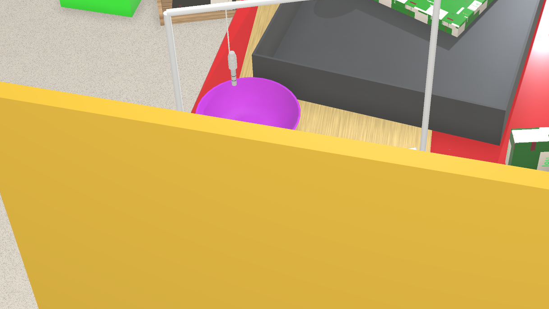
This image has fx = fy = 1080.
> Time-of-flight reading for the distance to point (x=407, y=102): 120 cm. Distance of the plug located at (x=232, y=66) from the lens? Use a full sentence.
Seen from the camera, the plug located at (x=232, y=66) lies at a depth of 97.9 cm.
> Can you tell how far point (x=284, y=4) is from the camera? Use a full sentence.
Seen from the camera, point (x=284, y=4) lies at a depth of 130.1 cm.
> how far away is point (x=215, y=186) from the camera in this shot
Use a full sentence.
Measured from the camera, point (x=215, y=186) is 74.1 cm away.
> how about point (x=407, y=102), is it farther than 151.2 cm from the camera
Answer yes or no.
no
